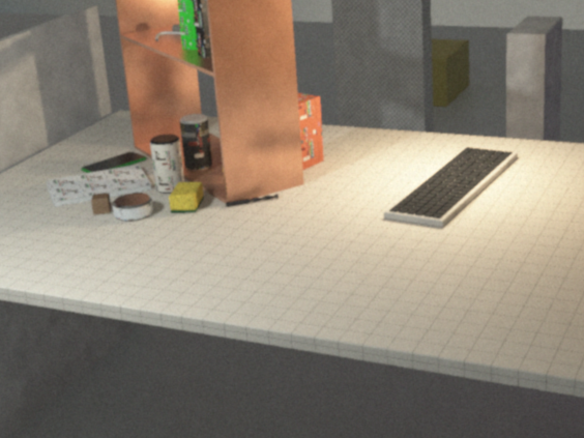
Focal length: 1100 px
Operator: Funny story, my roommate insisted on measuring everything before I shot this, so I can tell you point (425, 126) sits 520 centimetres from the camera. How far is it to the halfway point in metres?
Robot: 2.6 metres.
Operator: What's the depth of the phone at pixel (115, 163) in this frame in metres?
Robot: Approx. 3.25 metres.
